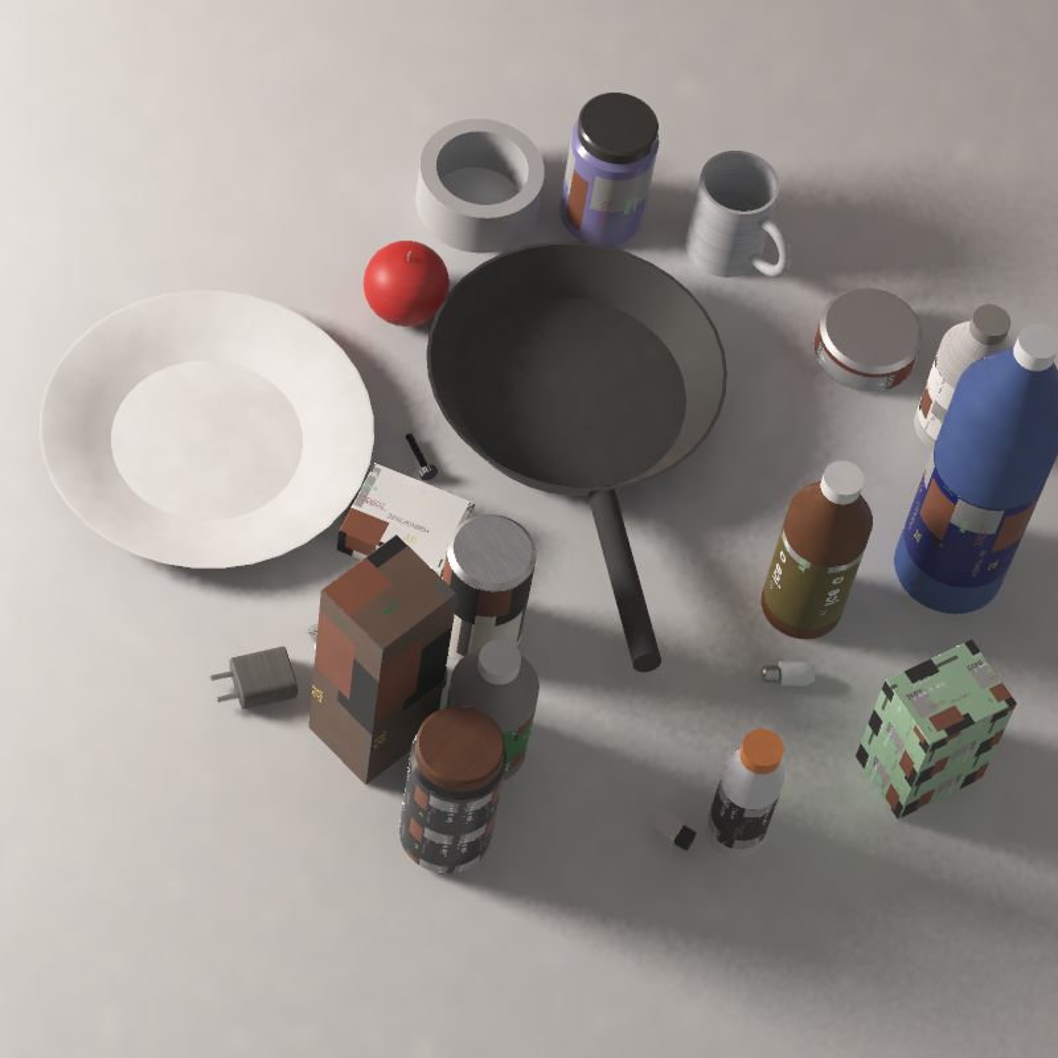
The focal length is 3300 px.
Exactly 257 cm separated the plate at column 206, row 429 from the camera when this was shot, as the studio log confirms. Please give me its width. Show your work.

Depth ≈ 257.0 cm (from the question)
Opposite edges: (40, 429), (373, 429)
Size in the image = 373 − 40 = 333 px
Physical size = depth × size in the image / focal length = 257.0 × 333 / 3300 = 25.9 cm
